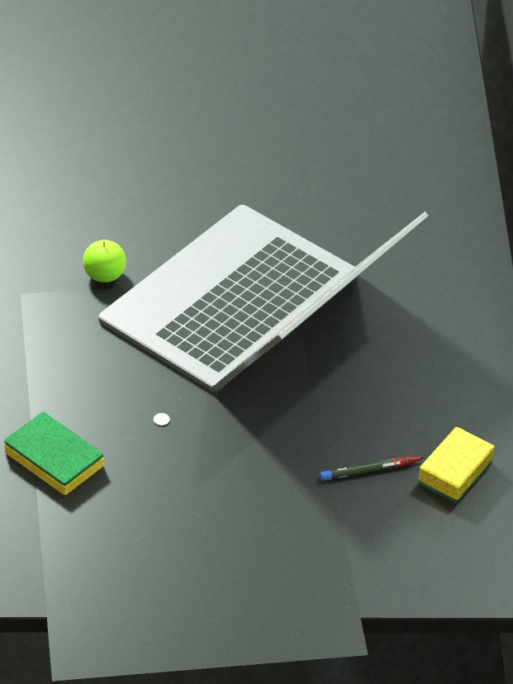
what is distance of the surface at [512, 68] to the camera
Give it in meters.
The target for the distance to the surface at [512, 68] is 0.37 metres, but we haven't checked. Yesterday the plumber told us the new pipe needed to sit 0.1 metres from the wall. 3.68
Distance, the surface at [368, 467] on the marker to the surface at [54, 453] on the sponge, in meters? 0.4
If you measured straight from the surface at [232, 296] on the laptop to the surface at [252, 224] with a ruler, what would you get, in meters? 0.15
